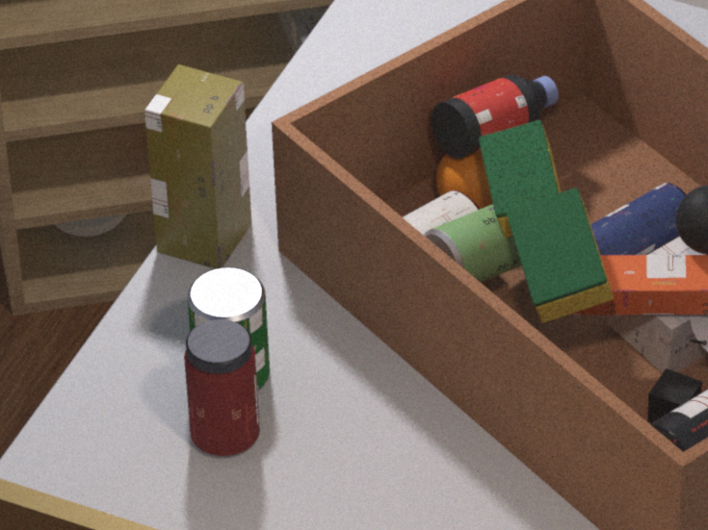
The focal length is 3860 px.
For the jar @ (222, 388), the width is 0.06 m.
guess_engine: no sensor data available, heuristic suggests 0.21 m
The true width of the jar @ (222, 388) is 0.06 m.
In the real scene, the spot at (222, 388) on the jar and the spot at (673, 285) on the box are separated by 0.44 m, point to point.
